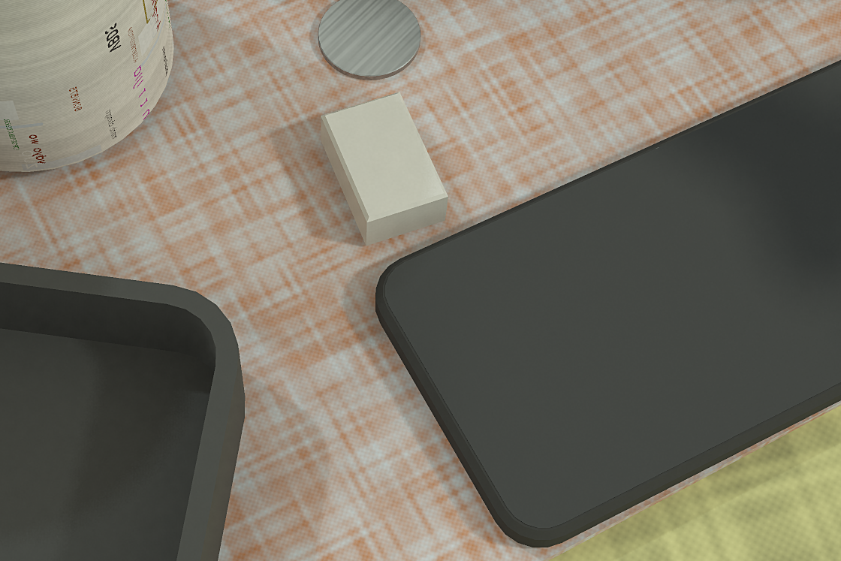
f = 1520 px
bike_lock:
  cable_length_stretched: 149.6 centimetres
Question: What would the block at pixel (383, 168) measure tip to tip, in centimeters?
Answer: 3.2

